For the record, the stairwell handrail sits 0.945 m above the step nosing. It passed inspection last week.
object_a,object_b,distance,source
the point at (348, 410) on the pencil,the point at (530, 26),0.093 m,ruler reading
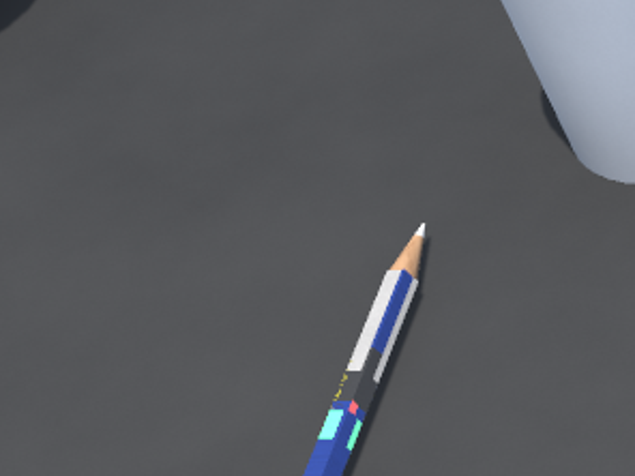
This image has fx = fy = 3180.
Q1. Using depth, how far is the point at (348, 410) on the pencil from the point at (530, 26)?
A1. 0.093 m.

